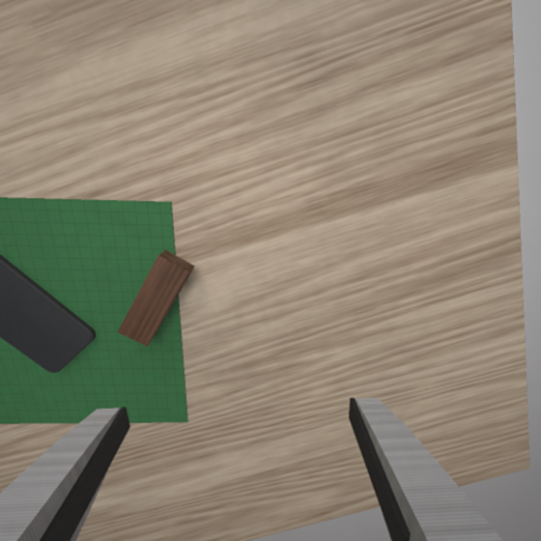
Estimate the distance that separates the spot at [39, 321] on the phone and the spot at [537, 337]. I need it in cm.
Approx. 152.5 centimetres.
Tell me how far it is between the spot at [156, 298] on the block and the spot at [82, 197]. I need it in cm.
Approx. 11.3 centimetres.
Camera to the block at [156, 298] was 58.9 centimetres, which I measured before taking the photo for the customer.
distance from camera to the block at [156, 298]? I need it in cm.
58.9 centimetres.
